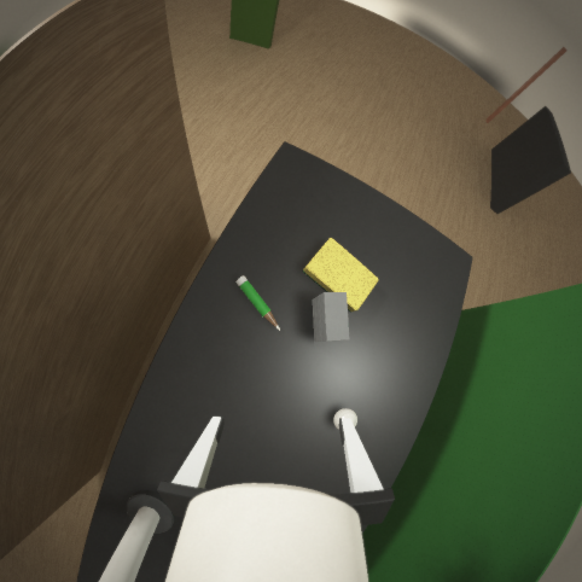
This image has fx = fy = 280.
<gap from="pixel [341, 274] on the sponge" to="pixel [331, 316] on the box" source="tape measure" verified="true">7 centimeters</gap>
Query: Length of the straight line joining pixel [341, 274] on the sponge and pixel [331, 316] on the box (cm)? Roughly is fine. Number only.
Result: 7
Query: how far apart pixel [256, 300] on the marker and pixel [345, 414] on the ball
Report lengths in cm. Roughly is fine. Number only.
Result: 18
